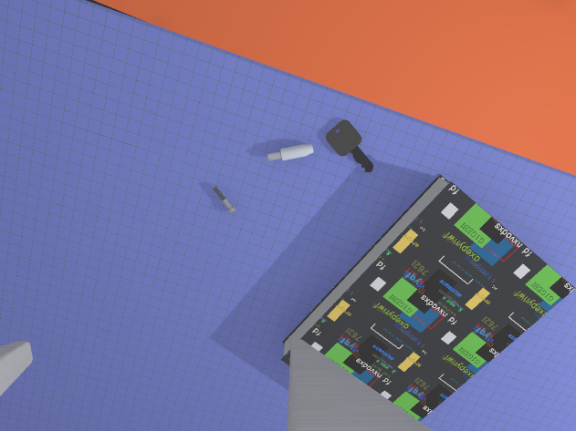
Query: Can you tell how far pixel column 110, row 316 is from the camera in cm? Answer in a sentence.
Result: The camera depth at pixel column 110, row 316 is 36.5 cm.
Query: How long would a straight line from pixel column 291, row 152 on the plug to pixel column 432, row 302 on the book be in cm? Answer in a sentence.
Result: The Euclidean distance from pixel column 291, row 152 on the plug to pixel column 432, row 302 on the book measures 16.4 cm.
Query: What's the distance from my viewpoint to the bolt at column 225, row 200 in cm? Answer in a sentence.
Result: The camera depth at the bolt at column 225, row 200 is 32.1 cm.
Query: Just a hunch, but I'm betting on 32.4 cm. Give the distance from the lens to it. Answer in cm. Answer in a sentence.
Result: Seen from the camera, the bolt at column 225, row 200 lies at a depth of 32.1 cm.
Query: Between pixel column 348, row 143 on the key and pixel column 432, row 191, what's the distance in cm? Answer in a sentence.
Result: Measured point to point, pixel column 348, row 143 on the key and pixel column 432, row 191 are 7.5 cm apart.
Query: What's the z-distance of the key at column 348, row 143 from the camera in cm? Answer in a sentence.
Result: Along the camera's viewing axis, the key at column 348, row 143 is 30.5 cm out.
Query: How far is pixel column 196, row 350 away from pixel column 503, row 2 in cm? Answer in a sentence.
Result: The 3D distance between pixel column 196, row 350 and pixel column 503, row 2 comes to 99.1 cm.
